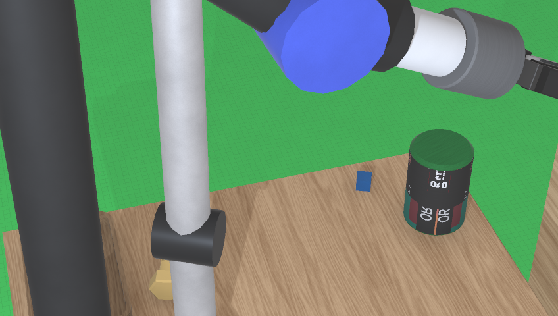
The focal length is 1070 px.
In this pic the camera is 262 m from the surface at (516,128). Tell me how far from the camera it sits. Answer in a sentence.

That 262 m doesn't fit this picture. I'd estimate 262 centimeters.

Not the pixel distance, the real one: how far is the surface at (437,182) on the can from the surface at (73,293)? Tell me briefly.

About 54 centimeters.

